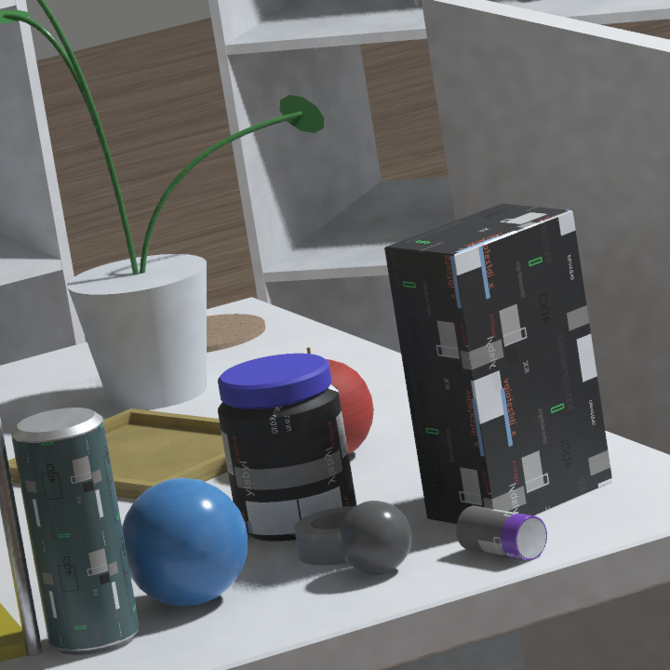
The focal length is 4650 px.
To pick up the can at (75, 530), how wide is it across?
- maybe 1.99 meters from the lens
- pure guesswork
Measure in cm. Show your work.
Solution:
Distance ≈ 264.2 cm
Edges: (30, 539), (120, 523)
Size in the image = √((120 − 30)² + (539 − 523)²) = 91 px
True size = distance × size in the image / focal length = 264.2 × 91 / 4650 = 5.2 cm
